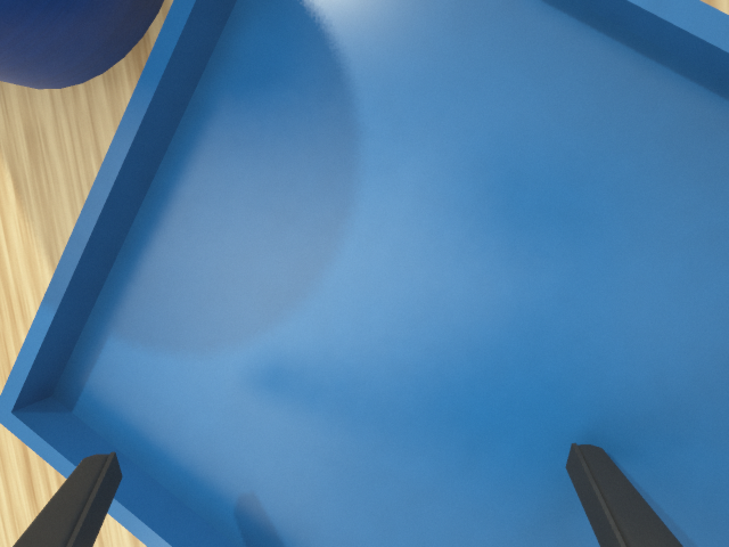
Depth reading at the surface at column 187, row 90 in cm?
roughly 13 centimeters
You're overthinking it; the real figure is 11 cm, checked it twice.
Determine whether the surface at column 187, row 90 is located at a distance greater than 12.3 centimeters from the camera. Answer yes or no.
no
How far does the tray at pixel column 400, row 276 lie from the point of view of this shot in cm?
roughly 10.5 centimeters
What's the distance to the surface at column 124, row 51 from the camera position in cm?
roughly 11.7 centimeters
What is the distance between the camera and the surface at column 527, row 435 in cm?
roughly 10.2 centimeters
